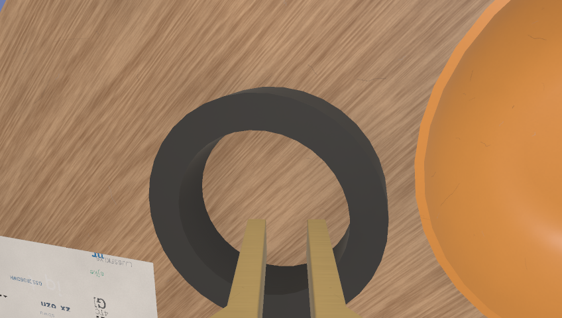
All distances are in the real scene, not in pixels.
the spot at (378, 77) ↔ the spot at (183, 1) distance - 9 centimeters.
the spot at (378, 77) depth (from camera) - 16 centimeters.
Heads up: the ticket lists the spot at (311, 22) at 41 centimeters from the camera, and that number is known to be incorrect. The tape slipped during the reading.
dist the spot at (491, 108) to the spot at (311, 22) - 8 centimeters.
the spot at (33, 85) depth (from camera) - 20 centimeters.
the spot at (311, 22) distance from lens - 16 centimeters.
